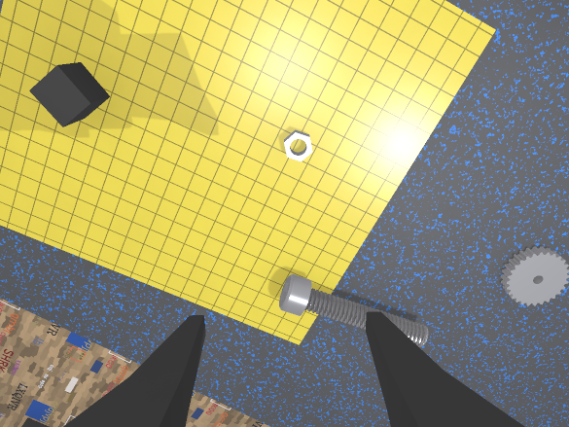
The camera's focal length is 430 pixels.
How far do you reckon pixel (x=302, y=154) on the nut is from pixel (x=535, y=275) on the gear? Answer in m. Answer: 0.22
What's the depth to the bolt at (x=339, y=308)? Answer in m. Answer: 0.356
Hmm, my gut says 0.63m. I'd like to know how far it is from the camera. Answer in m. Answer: 0.356
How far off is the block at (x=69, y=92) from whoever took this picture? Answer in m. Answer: 0.279
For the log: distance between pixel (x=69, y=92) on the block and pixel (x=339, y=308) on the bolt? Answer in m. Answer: 0.253
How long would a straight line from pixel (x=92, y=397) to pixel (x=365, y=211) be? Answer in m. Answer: 1.494
